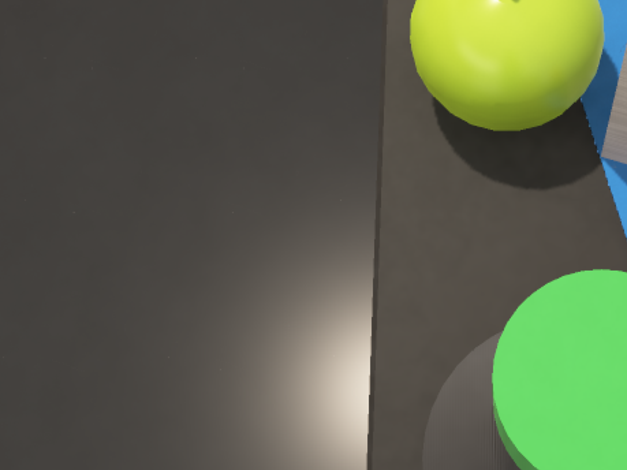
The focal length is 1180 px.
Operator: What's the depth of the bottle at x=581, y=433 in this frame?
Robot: 15.2 centimetres.
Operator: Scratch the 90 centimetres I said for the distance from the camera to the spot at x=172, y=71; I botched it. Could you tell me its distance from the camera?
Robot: 131.5 centimetres.
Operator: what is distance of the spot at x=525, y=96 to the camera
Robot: 36.7 centimetres.
